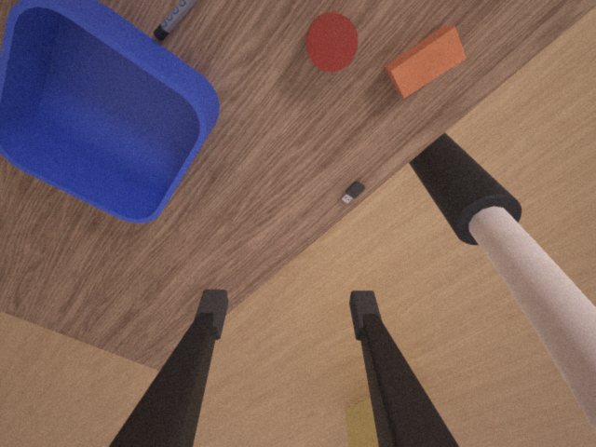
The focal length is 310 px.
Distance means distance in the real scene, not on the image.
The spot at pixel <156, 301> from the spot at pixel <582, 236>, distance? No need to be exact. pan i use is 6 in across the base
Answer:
approximately 64 in
